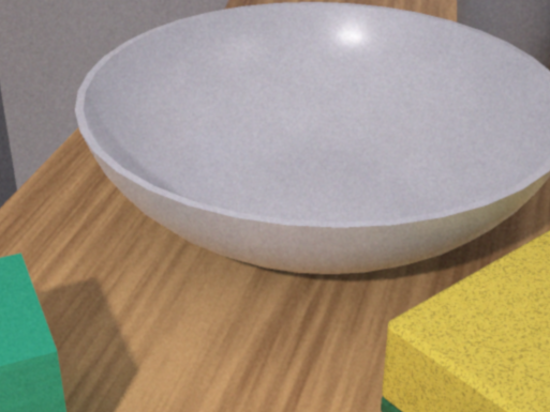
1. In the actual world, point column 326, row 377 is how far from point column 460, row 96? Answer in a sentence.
As the crow flies, point column 326, row 377 to point column 460, row 96 is 0.168 m.
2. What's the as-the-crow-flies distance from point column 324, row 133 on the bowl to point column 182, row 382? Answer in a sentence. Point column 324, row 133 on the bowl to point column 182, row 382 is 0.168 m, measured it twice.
The vector from point column 324, row 133 on the bowl to point column 182, row 382 has a length of 0.168 m.
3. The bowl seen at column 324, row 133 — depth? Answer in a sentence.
The distance between the lens and the bowl seen at column 324, row 133 is 0.446 m.
